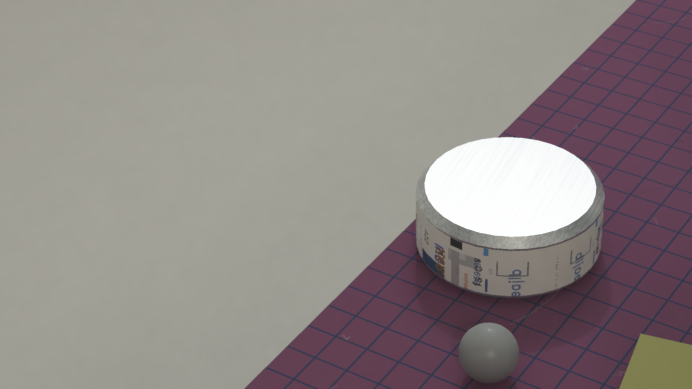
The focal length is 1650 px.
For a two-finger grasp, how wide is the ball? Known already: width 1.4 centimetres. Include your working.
True size = 1.4 cm (from the question)
Answer: 1.4 cm
